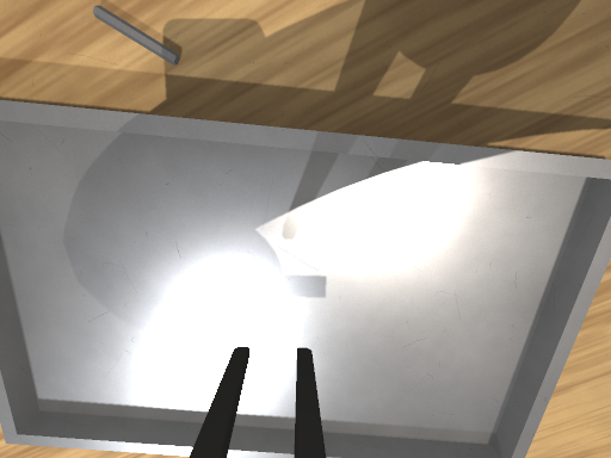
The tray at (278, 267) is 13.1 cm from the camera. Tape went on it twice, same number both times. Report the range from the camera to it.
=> 13.1 cm, as you mentioned.
